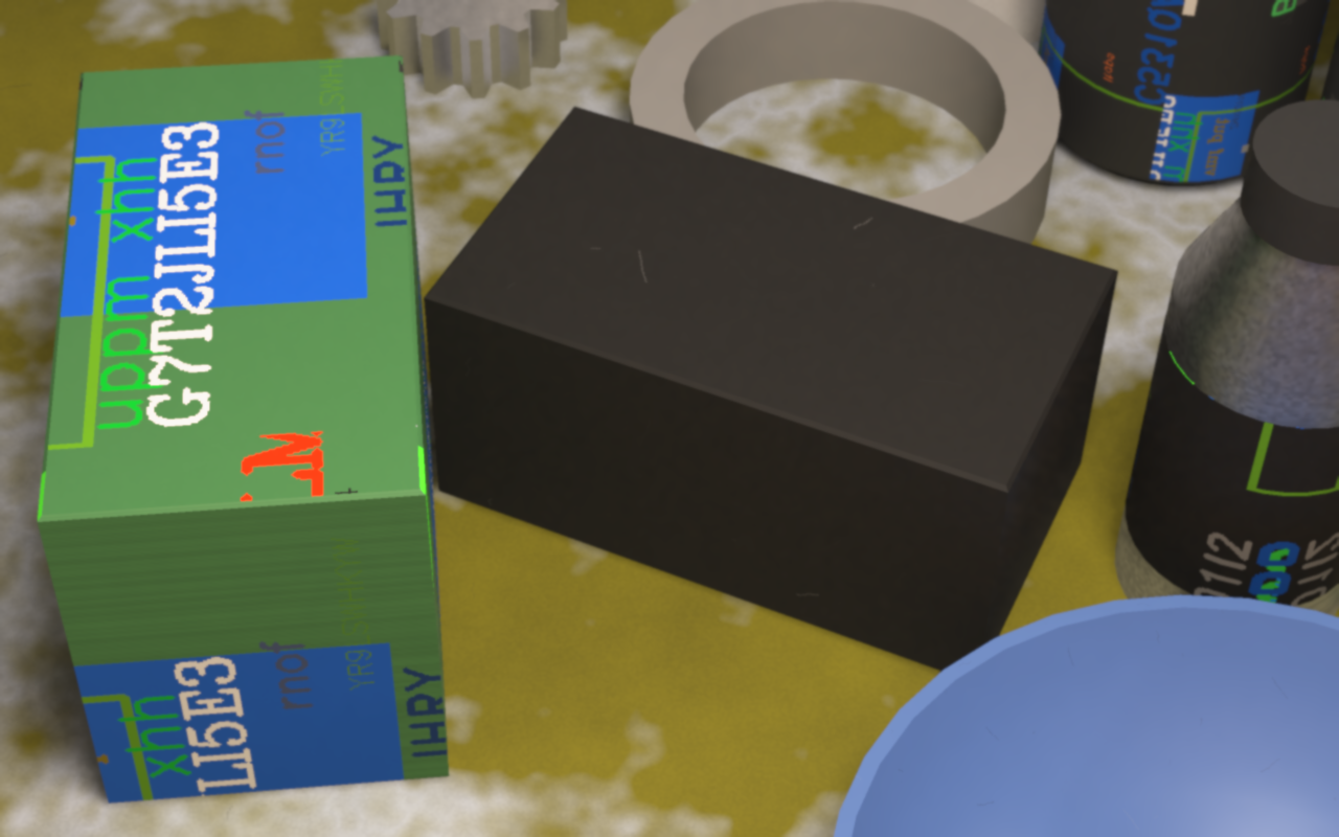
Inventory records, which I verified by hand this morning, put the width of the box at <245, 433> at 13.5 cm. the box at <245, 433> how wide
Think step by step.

Physical size ≈ 13.5 cm (from the question)
No estimate is needed, so the answer is 13.5 cm.
